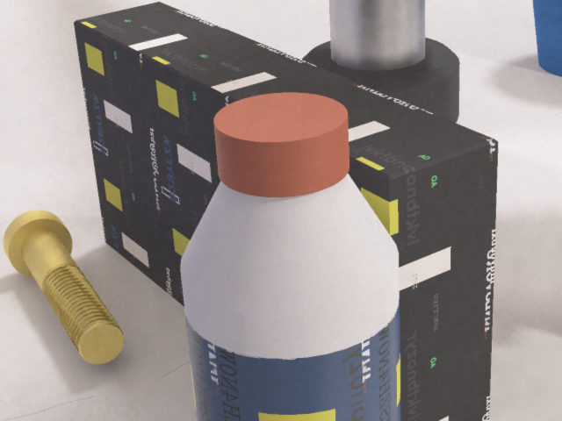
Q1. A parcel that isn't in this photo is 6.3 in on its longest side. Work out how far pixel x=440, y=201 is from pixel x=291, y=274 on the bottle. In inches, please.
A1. Roughly 2.4 in.

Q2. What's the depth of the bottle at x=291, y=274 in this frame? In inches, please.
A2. Roughly 9.5 in.

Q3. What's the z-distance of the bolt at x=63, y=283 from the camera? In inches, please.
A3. Roughly 15.1 in.

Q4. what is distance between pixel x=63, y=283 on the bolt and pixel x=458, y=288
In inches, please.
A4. Roughly 5.9 in.

